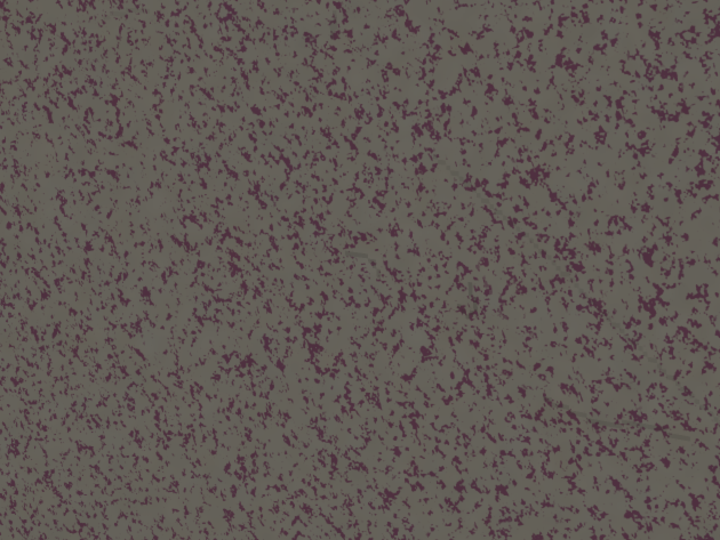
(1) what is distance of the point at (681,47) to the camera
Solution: Approx. 0.242 m
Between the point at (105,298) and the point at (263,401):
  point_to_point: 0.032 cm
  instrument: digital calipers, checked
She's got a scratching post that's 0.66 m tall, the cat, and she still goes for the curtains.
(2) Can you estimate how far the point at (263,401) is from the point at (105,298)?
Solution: About 0.032 m, going by the photo. Is 0.032 cm a typo?
